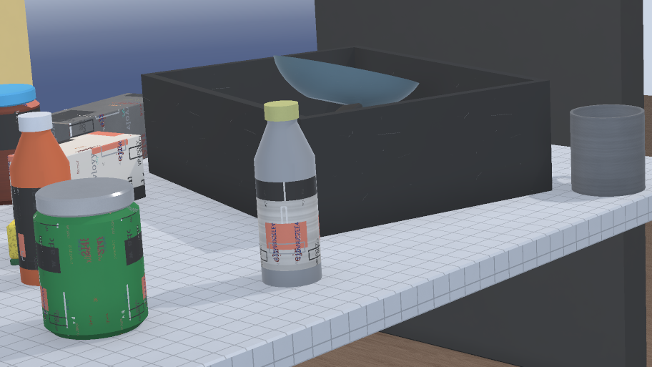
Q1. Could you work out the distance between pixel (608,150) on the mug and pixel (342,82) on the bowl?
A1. 0.31 meters

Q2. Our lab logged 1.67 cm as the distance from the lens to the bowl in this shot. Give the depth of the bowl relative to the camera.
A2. Roughly 1.67 meters. The 1.67 cm figure must have the wrong number or unit.

